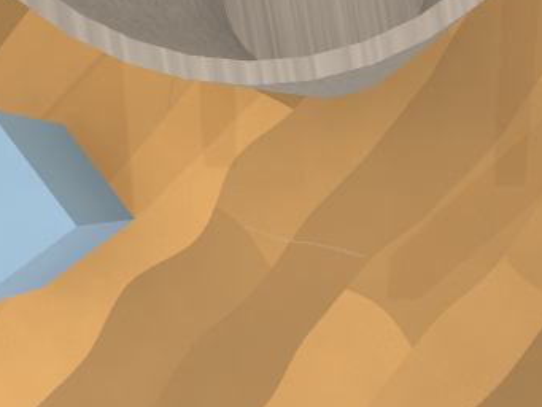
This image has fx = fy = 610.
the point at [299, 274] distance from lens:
18 cm.
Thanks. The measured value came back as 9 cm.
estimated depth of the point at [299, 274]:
9 cm.
